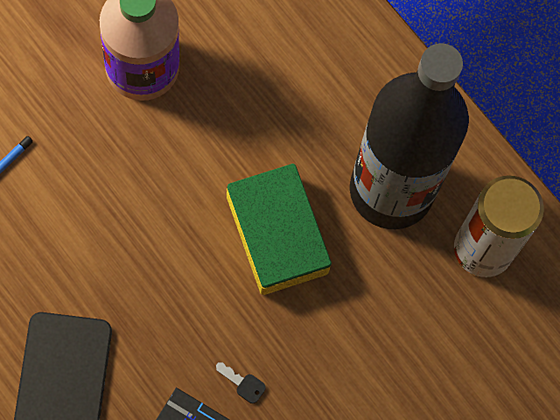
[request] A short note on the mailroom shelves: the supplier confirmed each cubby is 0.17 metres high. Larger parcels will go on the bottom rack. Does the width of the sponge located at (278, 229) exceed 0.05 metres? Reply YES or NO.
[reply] YES
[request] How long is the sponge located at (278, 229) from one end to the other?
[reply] About 0.1 metres
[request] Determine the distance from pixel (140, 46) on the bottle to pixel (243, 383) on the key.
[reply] About 0.3 metres
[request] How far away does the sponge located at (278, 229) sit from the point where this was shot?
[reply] About 1.42 metres
